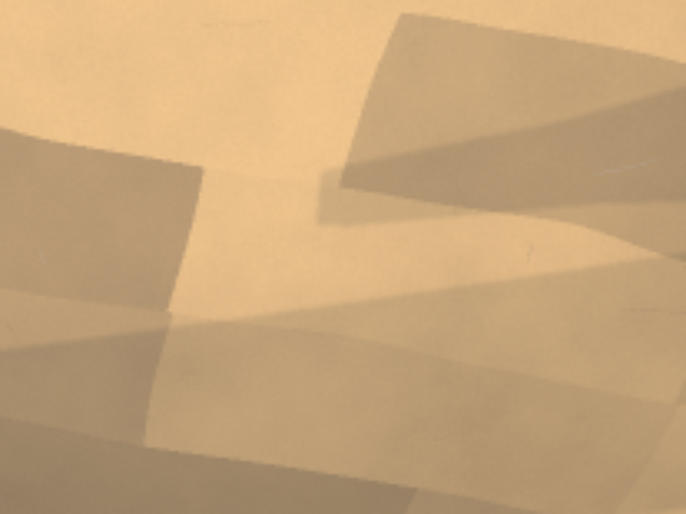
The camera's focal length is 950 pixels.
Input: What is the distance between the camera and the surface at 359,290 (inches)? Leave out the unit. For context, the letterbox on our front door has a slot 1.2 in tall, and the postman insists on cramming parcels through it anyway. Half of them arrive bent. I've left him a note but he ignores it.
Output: 8.6
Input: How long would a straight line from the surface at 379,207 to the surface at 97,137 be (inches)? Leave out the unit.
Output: 2.4
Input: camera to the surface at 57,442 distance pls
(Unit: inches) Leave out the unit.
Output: 8.7
